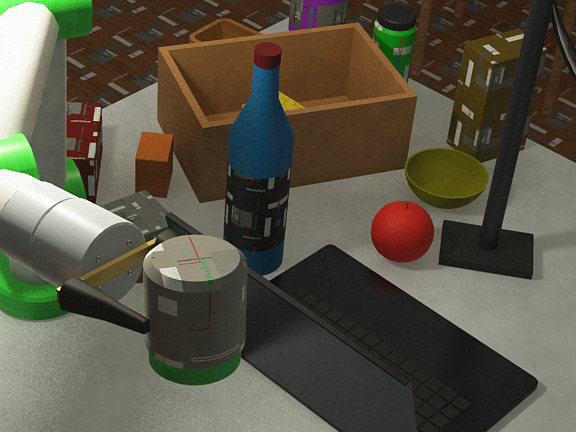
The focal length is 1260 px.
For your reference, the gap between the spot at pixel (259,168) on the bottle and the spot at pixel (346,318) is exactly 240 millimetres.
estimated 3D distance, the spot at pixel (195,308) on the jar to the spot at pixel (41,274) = 201 millimetres
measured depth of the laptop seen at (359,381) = 1417 millimetres
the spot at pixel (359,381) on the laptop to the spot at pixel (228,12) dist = 3044 millimetres
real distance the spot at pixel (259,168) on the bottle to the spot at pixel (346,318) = 240 millimetres
